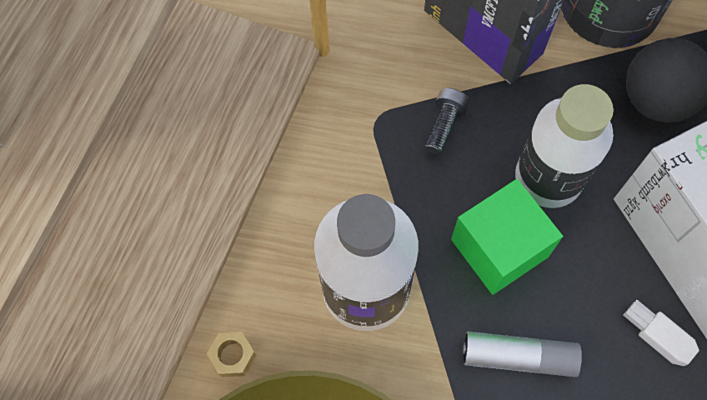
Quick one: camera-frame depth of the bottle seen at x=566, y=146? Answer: 0.499m
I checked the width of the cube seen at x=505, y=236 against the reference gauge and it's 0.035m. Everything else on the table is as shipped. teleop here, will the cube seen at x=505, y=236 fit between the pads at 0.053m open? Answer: yes
